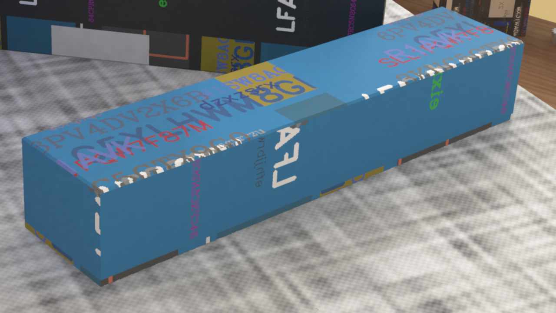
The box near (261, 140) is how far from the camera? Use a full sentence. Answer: The camera is separated from the box near (261, 140) by 0.444 m.
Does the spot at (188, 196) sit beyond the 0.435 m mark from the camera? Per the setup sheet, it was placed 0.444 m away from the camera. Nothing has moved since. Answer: Yes.
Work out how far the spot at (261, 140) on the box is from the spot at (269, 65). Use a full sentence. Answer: The 3D distance between the spot at (261, 140) on the box and the spot at (269, 65) comes to 0.058 m.
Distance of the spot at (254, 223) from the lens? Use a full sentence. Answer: The camera depth at the spot at (254, 223) is 0.473 m.
